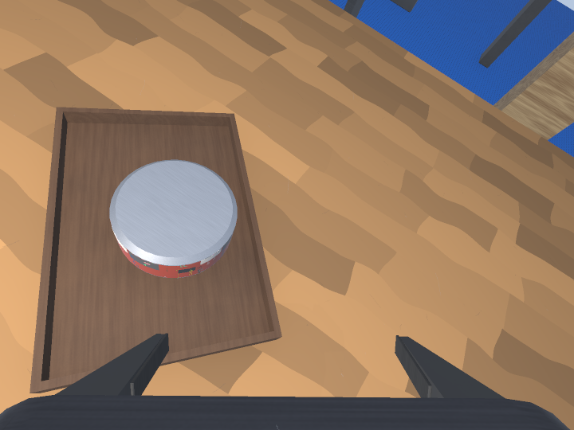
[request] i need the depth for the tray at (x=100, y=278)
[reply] Estimated at 8.6 inches.
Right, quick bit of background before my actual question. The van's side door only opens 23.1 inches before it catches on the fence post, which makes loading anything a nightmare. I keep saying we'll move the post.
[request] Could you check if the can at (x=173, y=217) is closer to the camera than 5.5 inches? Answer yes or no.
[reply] no
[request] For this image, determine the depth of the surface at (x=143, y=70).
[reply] It's 12.7 inches away.
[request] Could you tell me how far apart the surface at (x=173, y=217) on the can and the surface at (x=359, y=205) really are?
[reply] Just about 7.1 inches.
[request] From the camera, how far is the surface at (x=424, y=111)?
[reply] I'd estimate 16.9 inches.
